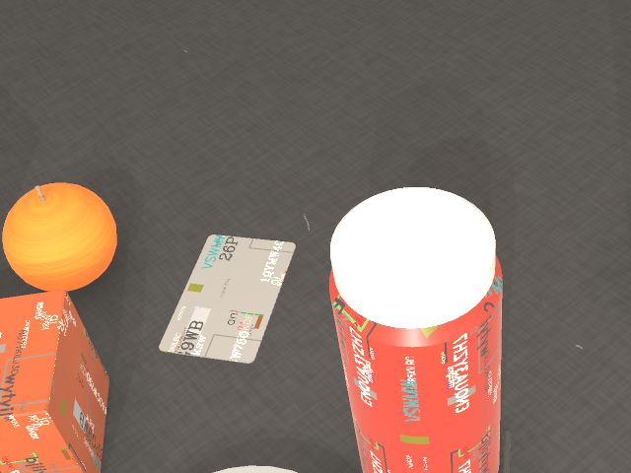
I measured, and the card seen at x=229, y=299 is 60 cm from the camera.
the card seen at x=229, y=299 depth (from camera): 60 cm.
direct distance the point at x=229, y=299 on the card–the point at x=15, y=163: 24 cm.
